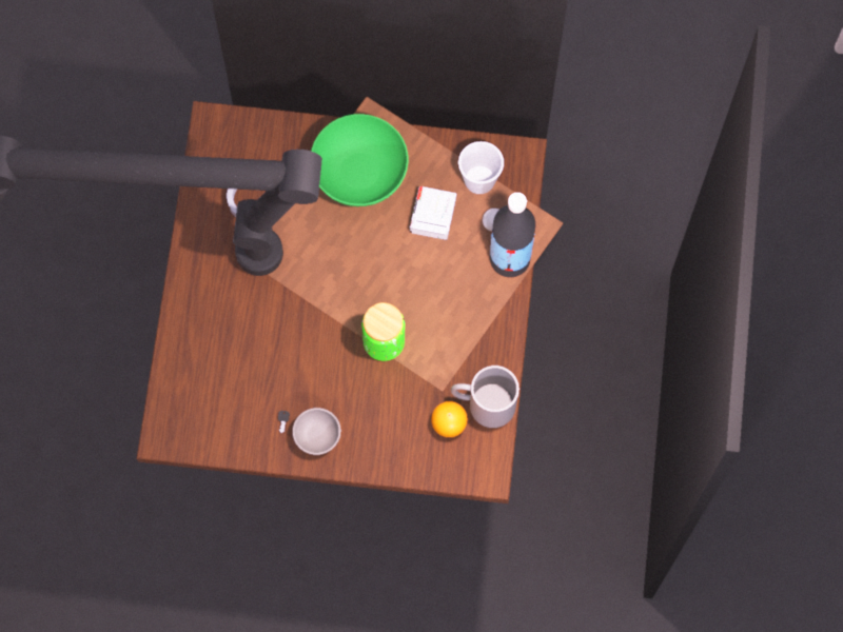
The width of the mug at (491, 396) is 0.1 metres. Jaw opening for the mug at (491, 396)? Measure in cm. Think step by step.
Real size ≈ 10.0 cm (from the question)
Answer: 10.0 cm
